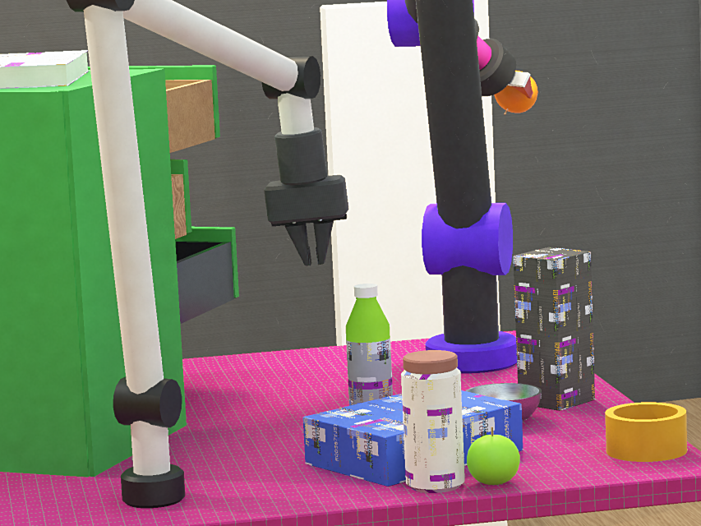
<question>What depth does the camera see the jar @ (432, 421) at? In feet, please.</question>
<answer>8.6</answer>
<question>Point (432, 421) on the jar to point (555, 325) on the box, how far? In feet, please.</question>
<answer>1.3</answer>
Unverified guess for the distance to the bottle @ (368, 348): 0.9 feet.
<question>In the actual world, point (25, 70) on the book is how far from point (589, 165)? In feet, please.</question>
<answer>9.5</answer>
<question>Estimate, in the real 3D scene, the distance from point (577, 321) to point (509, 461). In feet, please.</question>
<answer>1.3</answer>
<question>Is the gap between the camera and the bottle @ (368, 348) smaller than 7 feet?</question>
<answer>no</answer>
